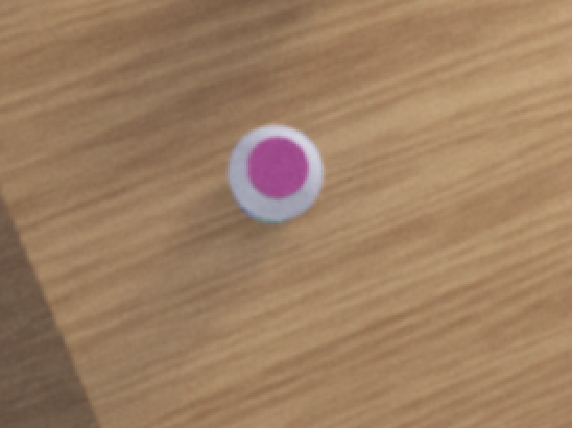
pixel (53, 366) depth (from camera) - 142.8 centimetres
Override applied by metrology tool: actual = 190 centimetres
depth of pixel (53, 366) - 190 centimetres
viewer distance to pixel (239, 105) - 67.6 centimetres
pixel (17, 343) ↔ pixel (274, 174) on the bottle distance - 153.7 centimetres
